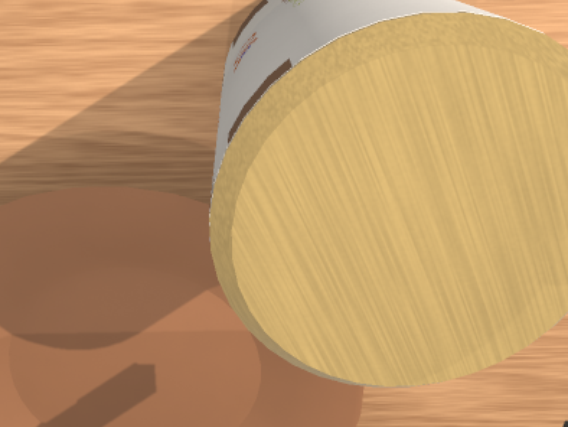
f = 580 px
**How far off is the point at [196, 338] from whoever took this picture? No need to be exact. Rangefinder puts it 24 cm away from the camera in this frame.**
24 cm

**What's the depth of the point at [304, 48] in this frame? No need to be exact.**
10 cm

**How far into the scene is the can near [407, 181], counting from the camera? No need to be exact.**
10 cm

